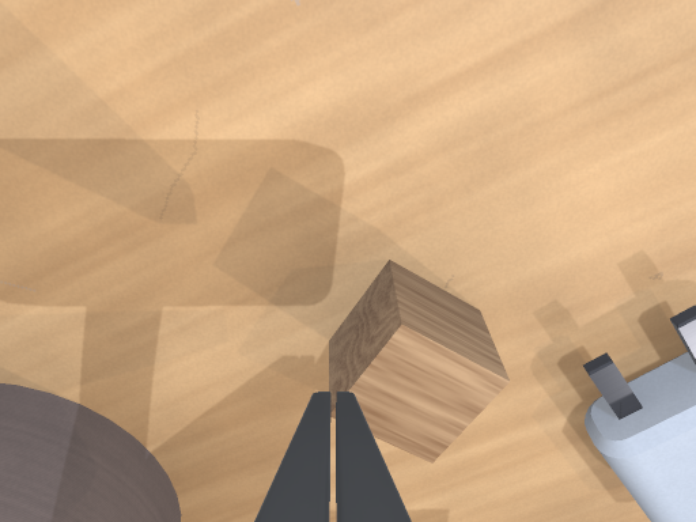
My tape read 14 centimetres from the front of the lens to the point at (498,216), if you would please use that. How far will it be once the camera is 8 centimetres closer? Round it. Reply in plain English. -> That comes to 6 centimetres.
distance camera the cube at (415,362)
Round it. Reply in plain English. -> Depth: 12 centimetres.
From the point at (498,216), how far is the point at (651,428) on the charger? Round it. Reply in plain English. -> It comes to 7 centimetres.
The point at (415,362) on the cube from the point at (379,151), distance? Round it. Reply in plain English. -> It comes to 5 centimetres.
